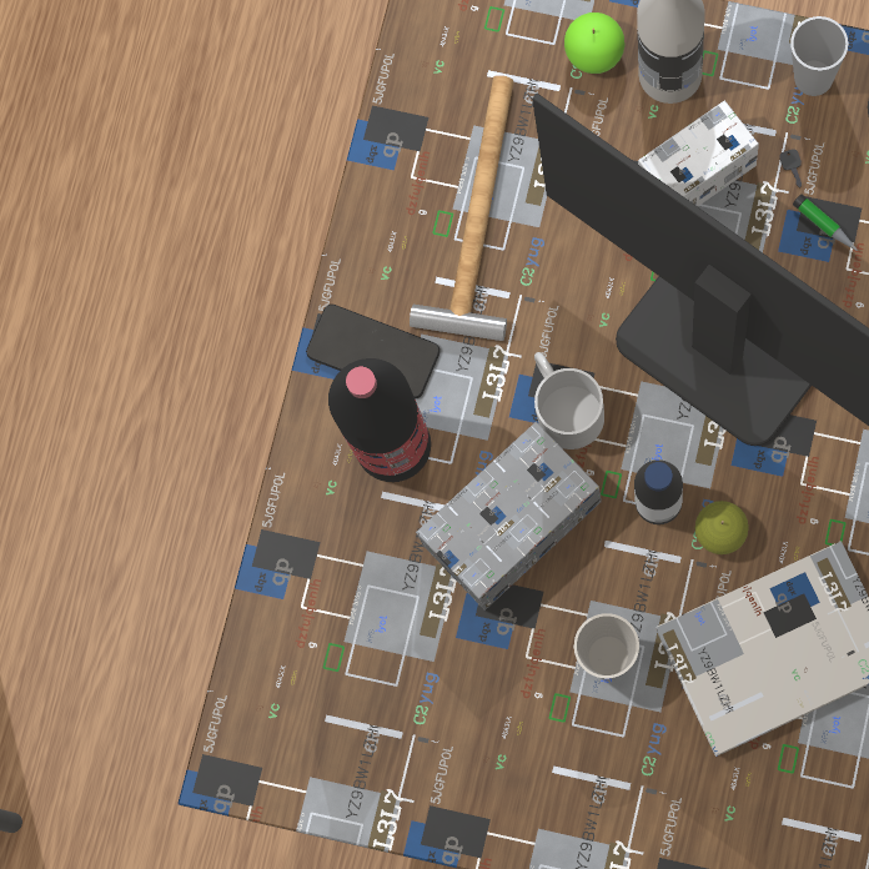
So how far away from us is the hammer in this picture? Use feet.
I'd estimate 9.3 ft.

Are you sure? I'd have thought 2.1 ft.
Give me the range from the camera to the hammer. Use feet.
It's 9.3 ft away.

